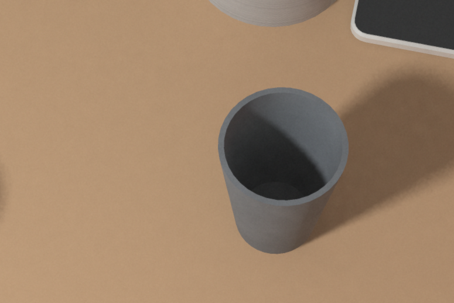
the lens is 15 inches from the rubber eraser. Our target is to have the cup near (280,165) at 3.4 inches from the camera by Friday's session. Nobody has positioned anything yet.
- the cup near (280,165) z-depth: 27.1 inches
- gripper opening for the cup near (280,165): 2.5 inches
